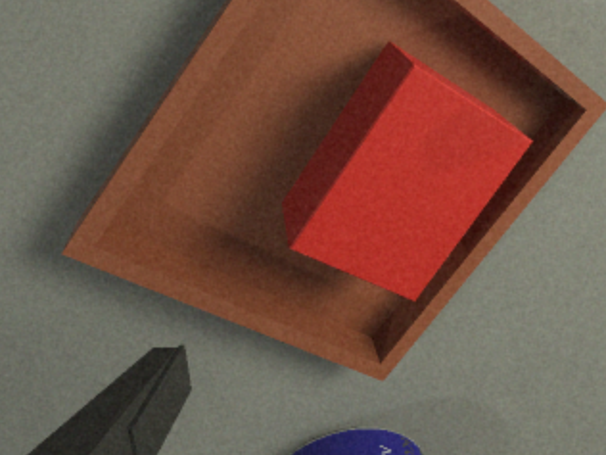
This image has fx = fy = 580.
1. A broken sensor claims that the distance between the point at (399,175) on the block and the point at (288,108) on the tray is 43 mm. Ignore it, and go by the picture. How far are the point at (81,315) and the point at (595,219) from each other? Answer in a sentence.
A string stretched from the point at (81,315) to the point at (595,219) would measure 217 mm.
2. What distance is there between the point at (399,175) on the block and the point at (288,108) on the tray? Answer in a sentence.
In the real scene, the point at (399,175) on the block and the point at (288,108) on the tray are separated by 48 mm, point to point.
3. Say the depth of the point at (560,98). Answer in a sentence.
The range from the camera to the point at (560,98) is 212 mm.
